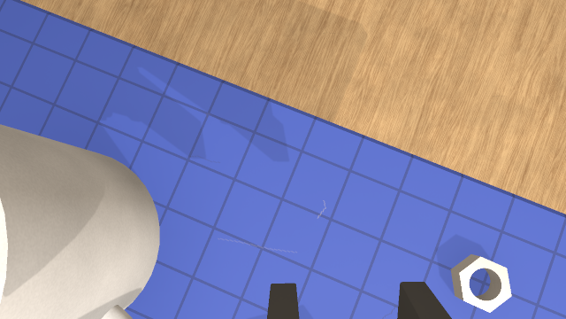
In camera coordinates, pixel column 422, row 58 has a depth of 87.9 centimeters.
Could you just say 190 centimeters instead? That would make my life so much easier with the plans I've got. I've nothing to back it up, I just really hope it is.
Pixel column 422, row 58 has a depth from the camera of 87.9 centimeters.
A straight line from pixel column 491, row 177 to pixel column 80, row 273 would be 86.6 centimeters long.
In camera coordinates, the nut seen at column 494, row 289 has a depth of 17.3 centimeters.
